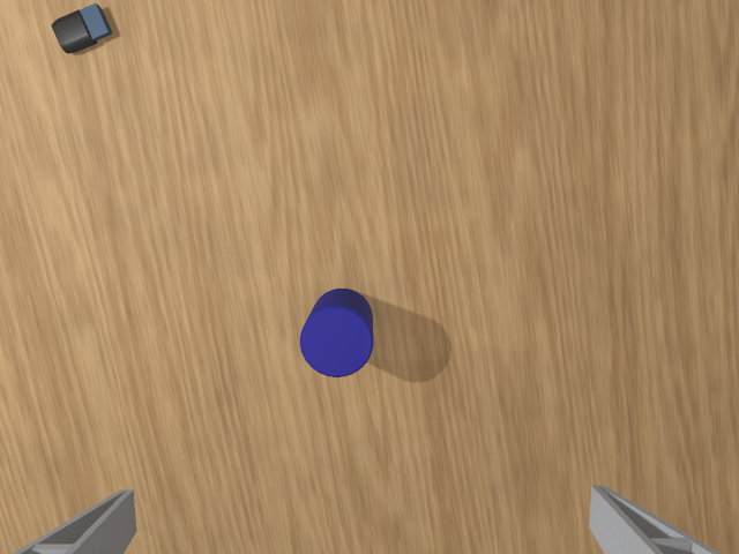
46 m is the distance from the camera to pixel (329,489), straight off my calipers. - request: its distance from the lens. Roughly 46 cm. The 46 m figure must have the wrong number or unit.
